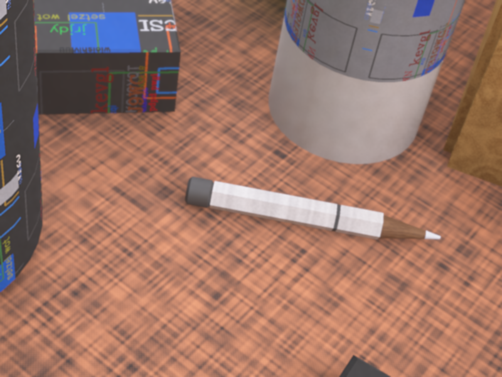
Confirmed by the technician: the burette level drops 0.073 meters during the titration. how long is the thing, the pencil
0.088 meters.
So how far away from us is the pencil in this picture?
0.316 meters.
